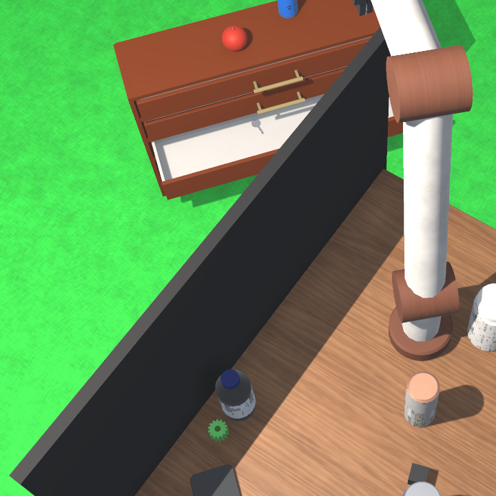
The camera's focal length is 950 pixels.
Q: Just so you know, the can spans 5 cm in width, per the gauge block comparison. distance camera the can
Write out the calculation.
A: True size: about 5.0 cm (given)
Endpoints: (406, 396), (436, 401)
Apparent size = sqrt((436 - 406)^2 + (401 - 396)^2) = 30 px
Distance from the camera = focal length * true size / apparent size = 950 * 5.0 / 30 = 158.3 cm
